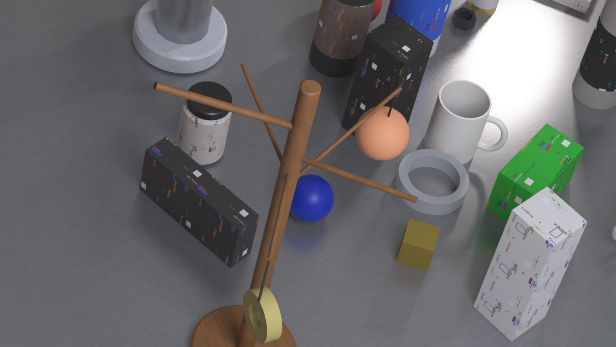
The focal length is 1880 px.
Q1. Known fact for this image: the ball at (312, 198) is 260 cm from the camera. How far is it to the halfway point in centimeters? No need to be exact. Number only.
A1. 130

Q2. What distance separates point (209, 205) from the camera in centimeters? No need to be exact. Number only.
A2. 253

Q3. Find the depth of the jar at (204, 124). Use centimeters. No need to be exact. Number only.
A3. 261

